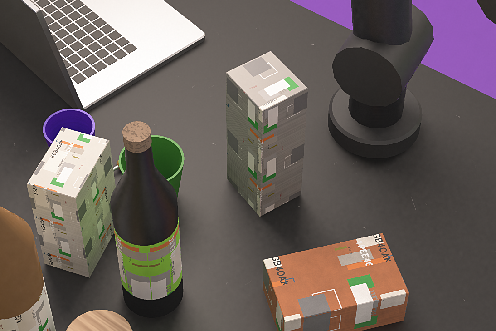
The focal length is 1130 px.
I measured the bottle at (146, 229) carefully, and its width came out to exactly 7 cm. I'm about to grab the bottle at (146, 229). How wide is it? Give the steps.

Real span = 7.0 cm (as stated)
There's nothing to calculate: the width is 7.0 cm.
